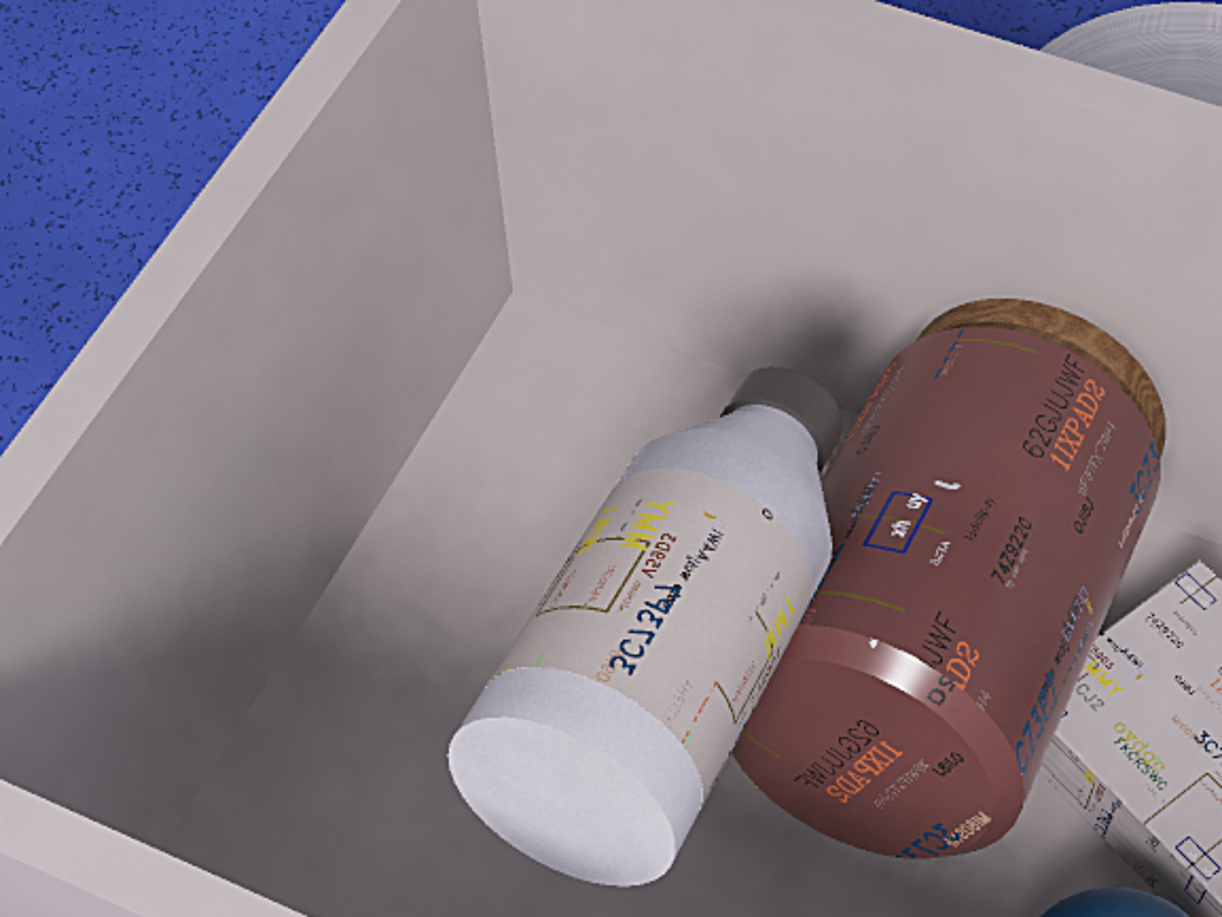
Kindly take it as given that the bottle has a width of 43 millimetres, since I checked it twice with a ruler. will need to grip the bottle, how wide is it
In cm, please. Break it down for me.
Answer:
Actual size = 4.3 cm (given)
Answer: 4.3 cm
